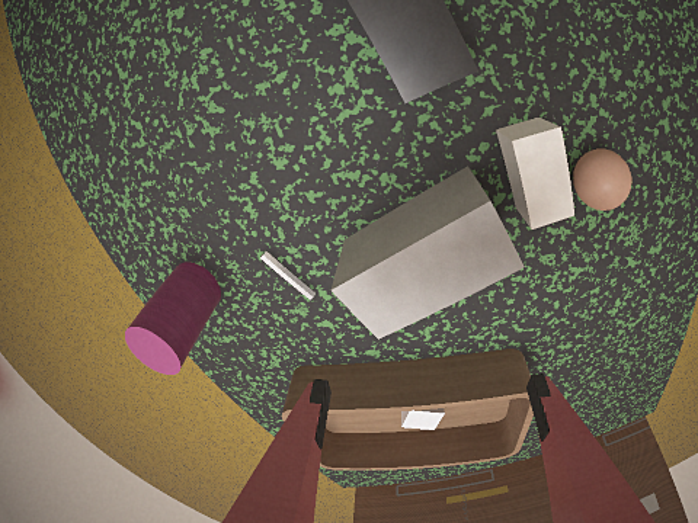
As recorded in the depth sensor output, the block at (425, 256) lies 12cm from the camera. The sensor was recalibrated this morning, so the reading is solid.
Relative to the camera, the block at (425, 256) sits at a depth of 12cm.
